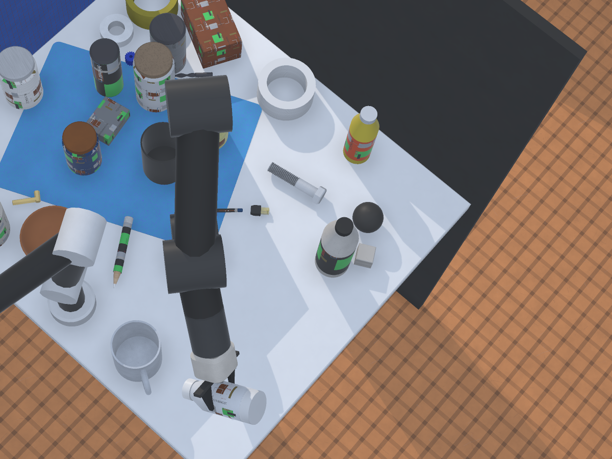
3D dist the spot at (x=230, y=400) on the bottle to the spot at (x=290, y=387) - 0.4 metres
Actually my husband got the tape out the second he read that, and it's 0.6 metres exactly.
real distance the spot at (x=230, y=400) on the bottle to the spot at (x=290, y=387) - 0.6 metres
